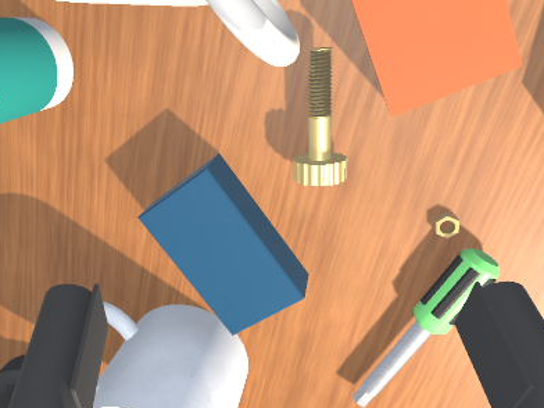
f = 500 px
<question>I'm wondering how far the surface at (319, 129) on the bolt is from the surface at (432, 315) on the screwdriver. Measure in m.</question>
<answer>roughly 0.103 metres</answer>
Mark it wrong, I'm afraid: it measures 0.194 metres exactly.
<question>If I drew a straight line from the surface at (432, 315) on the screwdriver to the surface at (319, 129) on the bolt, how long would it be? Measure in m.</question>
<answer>It comes to 0.194 metres.</answer>
